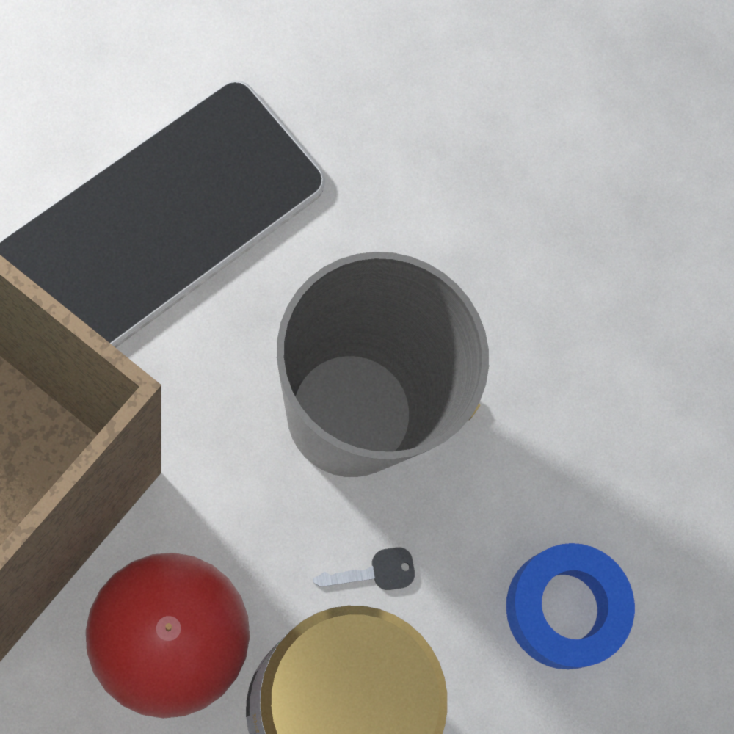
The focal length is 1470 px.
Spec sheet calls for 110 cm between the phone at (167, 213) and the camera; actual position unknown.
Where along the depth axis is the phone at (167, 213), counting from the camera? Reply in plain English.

The distance between the lens and the phone at (167, 213) is 72.1 cm.

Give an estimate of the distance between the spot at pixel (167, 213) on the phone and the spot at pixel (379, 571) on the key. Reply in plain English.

The distance from the spot at pixel (167, 213) on the phone to the spot at pixel (379, 571) on the key is 20.2 cm.

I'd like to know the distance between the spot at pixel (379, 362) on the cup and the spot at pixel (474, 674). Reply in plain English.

Measured in 3D, the distance from the spot at pixel (379, 362) on the cup to the spot at pixel (474, 674) is 15.5 cm.

